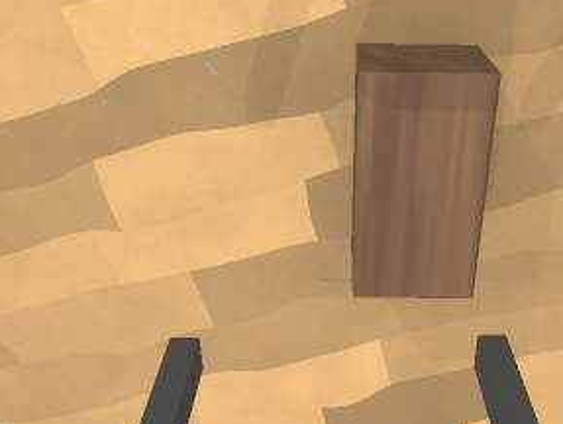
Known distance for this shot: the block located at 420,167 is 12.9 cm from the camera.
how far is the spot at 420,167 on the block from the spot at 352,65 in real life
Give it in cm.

3.3 cm

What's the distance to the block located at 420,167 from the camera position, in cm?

12.9 cm

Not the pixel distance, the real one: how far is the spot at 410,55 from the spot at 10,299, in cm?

12.7 cm

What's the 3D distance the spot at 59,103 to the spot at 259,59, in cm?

4.9 cm

